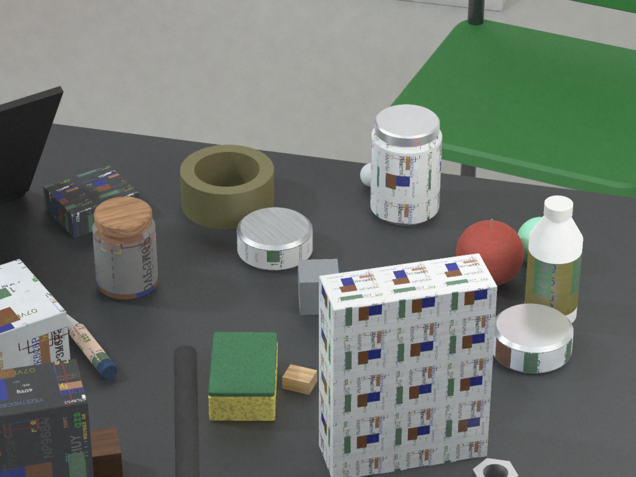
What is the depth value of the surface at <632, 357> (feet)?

7 feet.

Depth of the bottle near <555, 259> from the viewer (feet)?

7 feet.

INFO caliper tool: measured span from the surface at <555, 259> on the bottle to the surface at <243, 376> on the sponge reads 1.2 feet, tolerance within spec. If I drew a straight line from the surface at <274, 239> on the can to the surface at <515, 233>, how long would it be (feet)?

0.9 feet.

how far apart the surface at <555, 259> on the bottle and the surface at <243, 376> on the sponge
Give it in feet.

1.2 feet.

